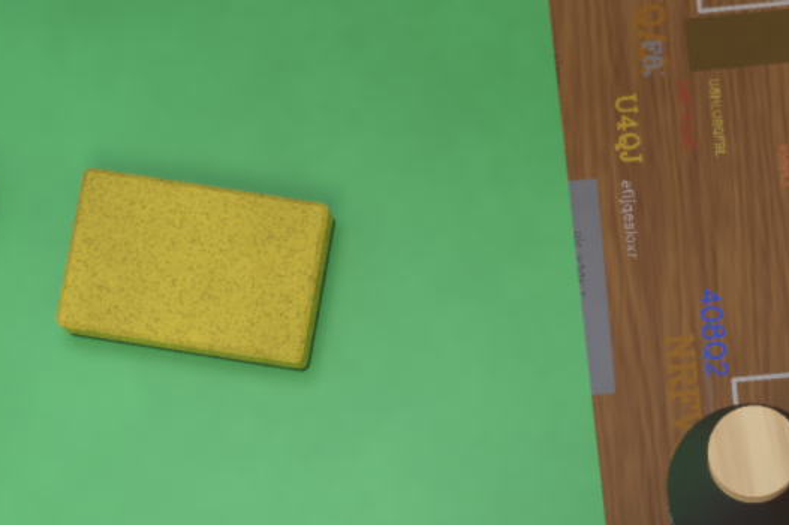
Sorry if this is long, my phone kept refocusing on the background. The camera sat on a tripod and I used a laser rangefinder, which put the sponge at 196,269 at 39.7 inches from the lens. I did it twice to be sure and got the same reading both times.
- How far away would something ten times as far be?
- 397 inches
